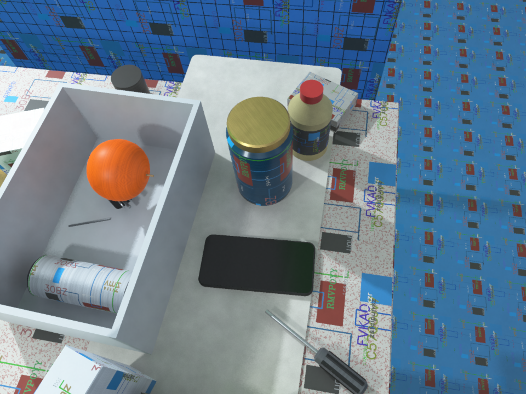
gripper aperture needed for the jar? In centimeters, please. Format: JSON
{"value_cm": 7.5}
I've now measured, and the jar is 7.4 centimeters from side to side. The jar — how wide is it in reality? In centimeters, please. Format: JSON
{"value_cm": 7.4}
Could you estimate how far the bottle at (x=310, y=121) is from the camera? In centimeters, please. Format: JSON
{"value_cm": 54.2}
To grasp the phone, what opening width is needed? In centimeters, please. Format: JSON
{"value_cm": 7}
